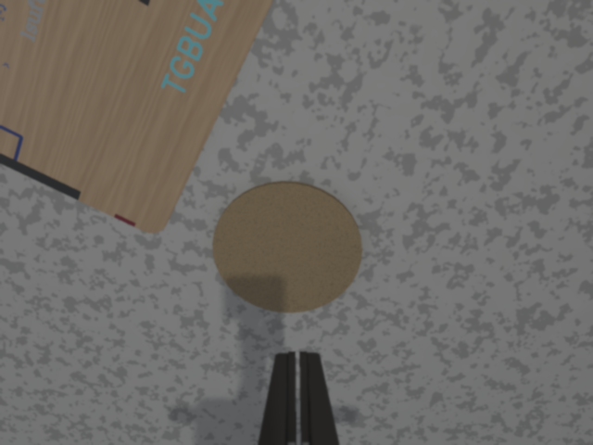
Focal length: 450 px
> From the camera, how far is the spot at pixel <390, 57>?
242mm
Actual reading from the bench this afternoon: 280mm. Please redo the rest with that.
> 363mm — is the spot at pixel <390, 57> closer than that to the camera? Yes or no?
Yes
